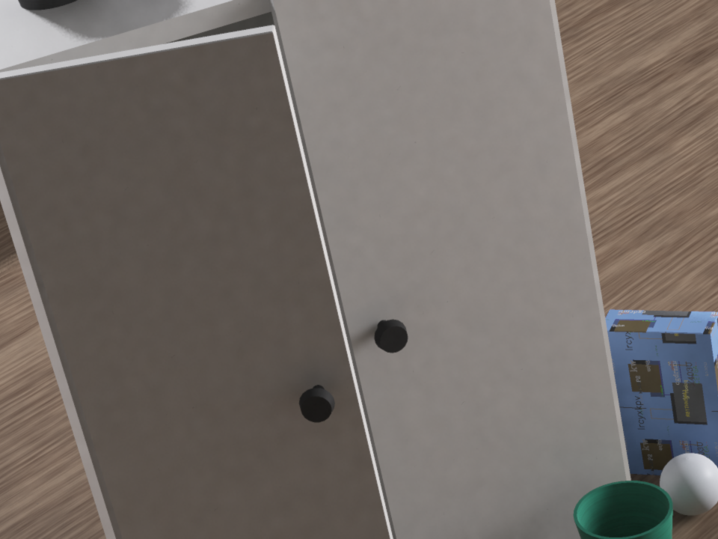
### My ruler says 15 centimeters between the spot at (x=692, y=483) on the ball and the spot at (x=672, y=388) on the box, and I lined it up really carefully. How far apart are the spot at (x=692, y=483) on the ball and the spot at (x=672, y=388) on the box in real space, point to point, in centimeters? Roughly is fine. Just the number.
15

